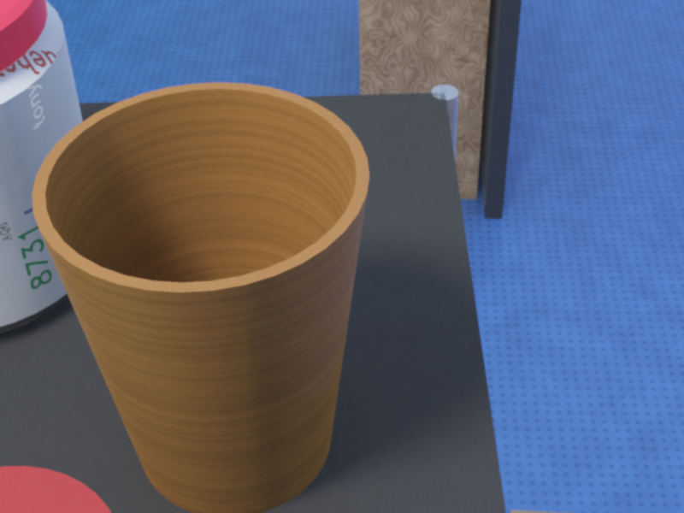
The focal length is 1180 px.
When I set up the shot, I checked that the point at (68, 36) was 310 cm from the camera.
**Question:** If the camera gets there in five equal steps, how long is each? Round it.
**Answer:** 62 cm

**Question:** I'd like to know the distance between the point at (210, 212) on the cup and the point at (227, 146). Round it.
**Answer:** 2 cm

